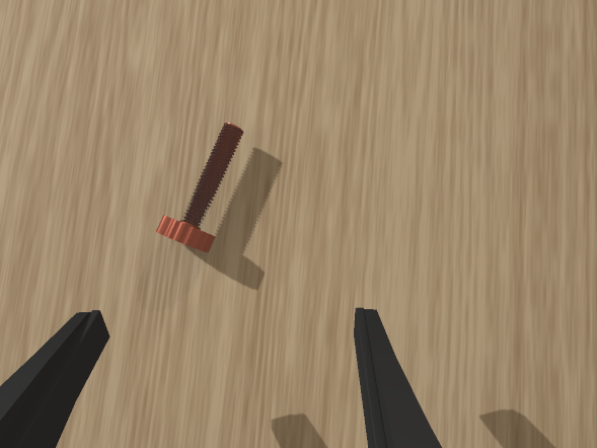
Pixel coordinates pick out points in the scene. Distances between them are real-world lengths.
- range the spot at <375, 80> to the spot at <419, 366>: 10.8cm
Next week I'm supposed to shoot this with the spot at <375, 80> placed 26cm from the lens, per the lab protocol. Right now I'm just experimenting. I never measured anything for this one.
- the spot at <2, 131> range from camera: 16.5cm
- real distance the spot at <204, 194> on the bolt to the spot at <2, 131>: 9cm
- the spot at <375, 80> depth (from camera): 16.1cm
